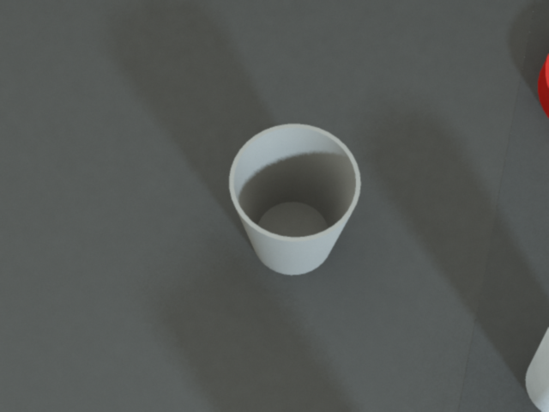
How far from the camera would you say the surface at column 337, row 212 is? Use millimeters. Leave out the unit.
677
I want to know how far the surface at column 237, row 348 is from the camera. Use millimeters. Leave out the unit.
671
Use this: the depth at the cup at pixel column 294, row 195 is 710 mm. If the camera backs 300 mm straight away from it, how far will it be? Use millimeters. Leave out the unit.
1010
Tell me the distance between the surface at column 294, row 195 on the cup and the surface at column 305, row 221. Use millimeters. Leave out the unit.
22
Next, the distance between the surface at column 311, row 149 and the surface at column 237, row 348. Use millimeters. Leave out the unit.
154
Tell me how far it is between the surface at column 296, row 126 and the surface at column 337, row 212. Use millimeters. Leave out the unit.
77
